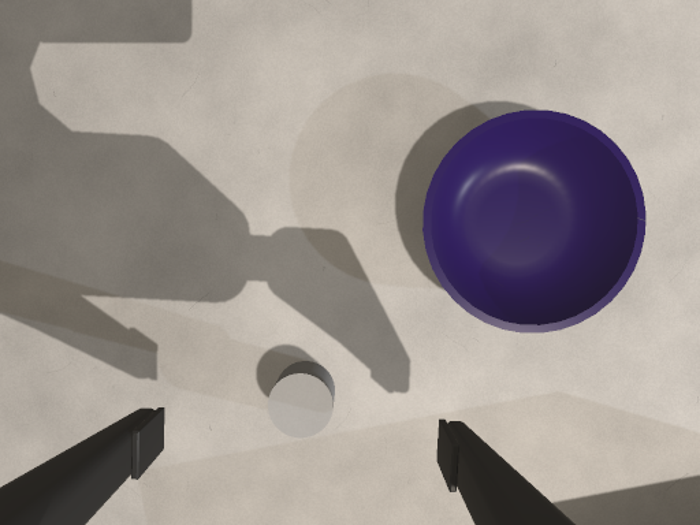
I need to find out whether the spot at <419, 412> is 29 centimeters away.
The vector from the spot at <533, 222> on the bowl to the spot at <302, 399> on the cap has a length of 11.4 centimeters.
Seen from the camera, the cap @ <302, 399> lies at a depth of 16.4 centimeters.
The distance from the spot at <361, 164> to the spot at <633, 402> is 14.9 centimeters.
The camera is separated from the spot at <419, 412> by 18.3 centimeters.
